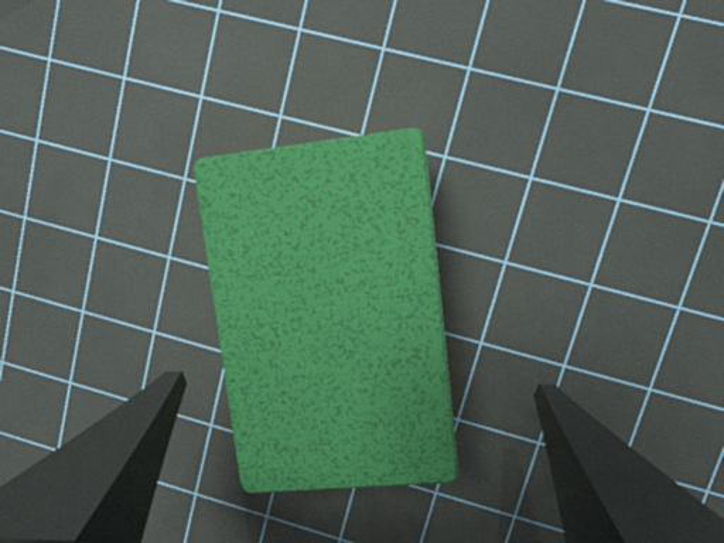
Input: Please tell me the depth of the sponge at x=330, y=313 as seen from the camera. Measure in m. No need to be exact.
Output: 0.12 m
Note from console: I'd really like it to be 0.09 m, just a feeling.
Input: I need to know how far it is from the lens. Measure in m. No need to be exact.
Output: 0.12 m
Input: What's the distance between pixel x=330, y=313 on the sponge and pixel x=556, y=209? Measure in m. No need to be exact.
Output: 0.08 m
